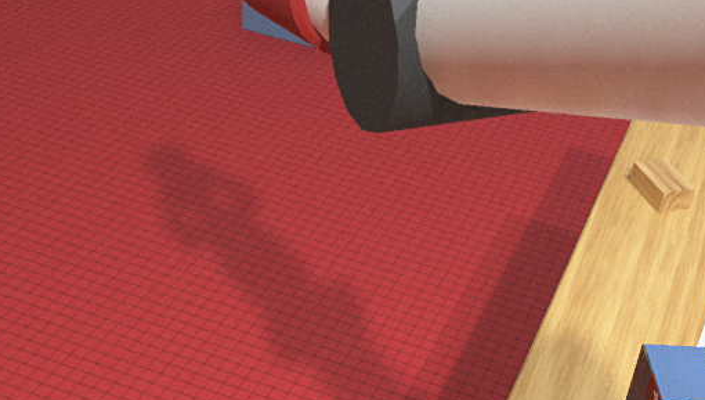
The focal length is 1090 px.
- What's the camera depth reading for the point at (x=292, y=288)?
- 1839 mm.
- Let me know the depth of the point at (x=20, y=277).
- 1816 mm.
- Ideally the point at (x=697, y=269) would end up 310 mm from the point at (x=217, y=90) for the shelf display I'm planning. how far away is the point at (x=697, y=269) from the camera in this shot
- 834 mm.
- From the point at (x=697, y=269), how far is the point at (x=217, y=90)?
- 1678 mm.
